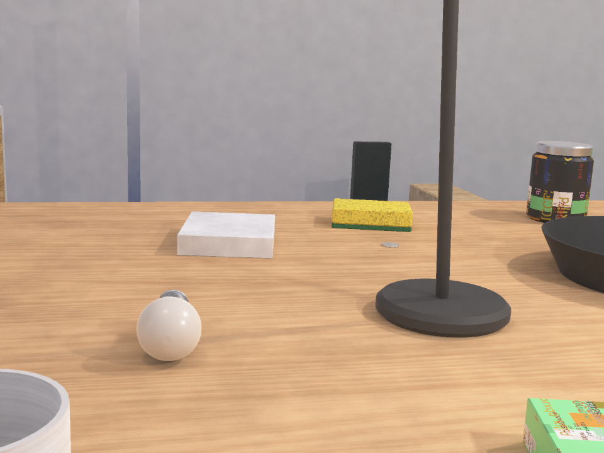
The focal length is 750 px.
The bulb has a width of 4.6cm.
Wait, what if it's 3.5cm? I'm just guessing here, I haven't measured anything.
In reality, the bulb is 4.6cm wide.
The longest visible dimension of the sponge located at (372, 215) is 10.5cm.
